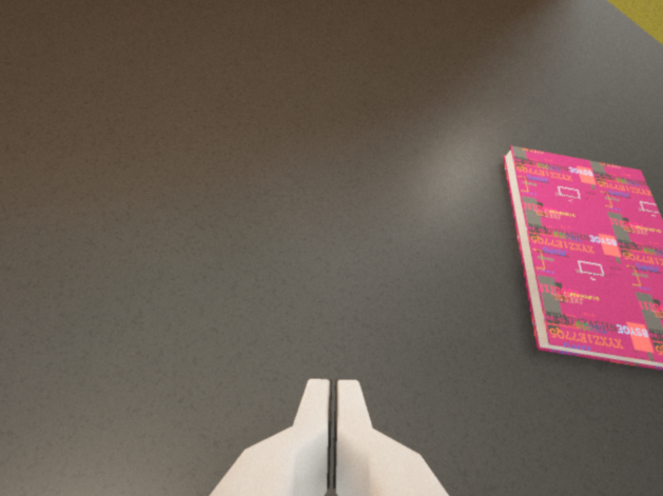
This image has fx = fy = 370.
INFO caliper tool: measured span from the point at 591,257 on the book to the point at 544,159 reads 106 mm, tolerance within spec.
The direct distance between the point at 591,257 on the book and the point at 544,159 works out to 106 mm.
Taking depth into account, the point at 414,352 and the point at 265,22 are 403 mm apart.
